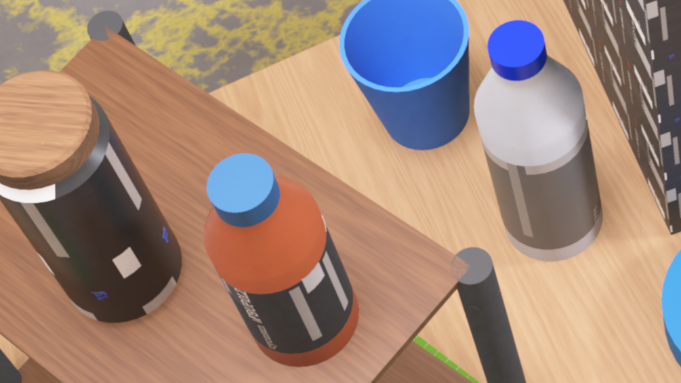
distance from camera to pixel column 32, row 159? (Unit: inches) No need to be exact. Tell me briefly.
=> It's about 32 in away.
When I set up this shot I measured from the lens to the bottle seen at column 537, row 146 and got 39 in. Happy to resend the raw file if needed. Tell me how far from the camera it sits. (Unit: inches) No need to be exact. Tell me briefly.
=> It's 39 in, as stated.
